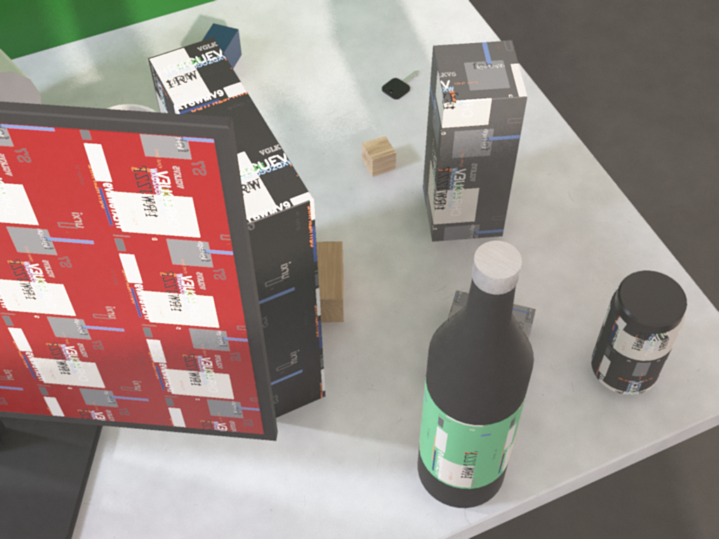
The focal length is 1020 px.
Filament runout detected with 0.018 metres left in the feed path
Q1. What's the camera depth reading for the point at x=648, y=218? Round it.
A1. 1.93 metres

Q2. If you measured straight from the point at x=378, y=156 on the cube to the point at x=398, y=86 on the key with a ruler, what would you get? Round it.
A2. 0.13 metres

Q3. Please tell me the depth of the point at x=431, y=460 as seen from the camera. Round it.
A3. 0.83 metres

